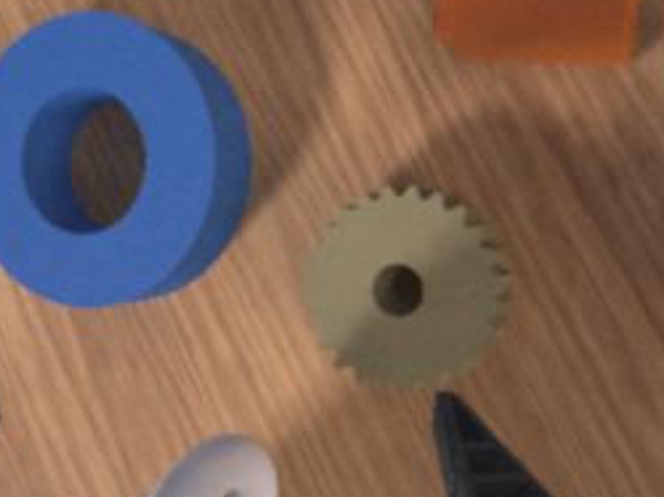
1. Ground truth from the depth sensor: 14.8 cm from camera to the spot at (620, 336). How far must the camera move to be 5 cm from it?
That comes to 9.8 cm.
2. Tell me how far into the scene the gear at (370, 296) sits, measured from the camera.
The depth is 14.7 cm.
